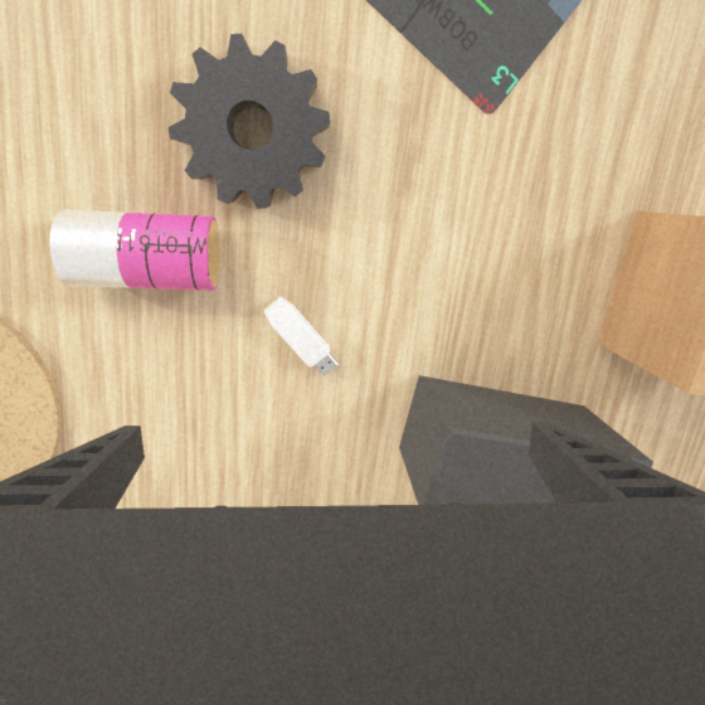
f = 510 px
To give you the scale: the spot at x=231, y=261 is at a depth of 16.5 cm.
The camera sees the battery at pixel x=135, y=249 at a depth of 14.1 cm.
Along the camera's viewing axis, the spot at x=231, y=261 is 16.5 cm out.
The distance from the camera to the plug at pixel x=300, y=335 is 16.7 cm.
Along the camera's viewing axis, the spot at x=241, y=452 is 18.6 cm out.
